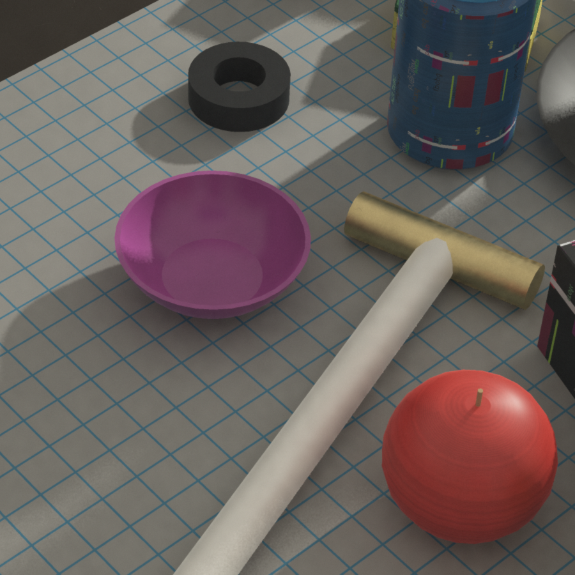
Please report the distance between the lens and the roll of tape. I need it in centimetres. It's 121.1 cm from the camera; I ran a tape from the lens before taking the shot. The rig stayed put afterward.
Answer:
121.1 cm
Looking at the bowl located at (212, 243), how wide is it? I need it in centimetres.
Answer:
11.5 cm
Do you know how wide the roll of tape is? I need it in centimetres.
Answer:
6.6 cm
